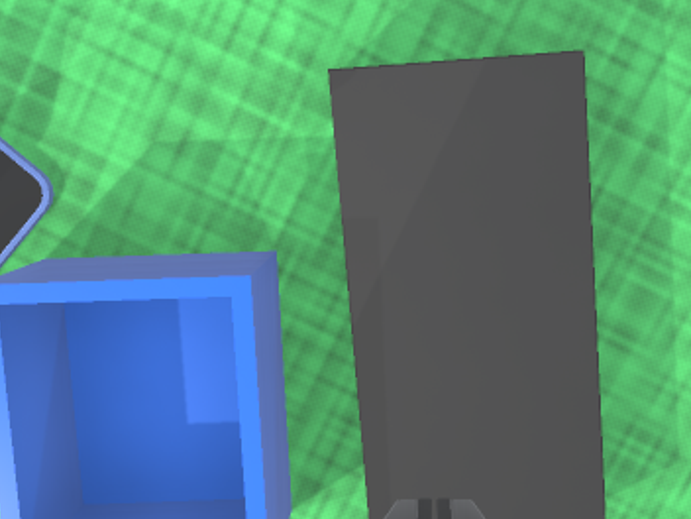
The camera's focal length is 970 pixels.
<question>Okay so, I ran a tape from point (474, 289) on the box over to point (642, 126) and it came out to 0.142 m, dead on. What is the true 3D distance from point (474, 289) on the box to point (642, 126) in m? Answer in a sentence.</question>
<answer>As the crow flies, point (474, 289) on the box to point (642, 126) is 0.142 m.</answer>
